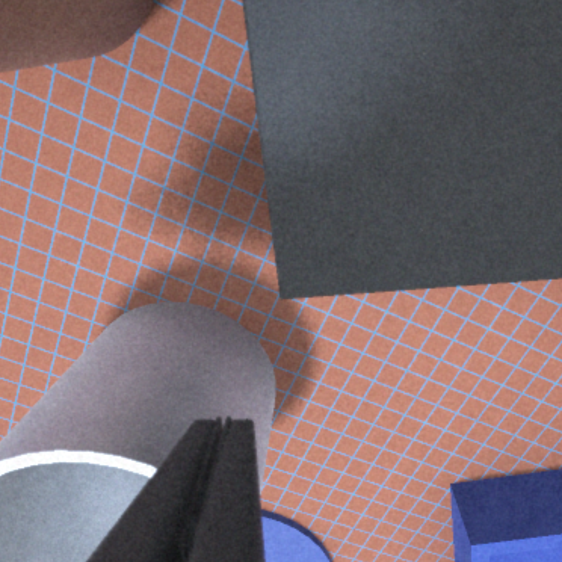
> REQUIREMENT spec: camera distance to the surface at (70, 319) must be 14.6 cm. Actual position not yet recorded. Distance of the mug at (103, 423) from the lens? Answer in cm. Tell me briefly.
Approximately 11 centimeters.
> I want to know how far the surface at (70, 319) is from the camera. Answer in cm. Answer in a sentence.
It's roughly 18.1 centimeters from the lens.
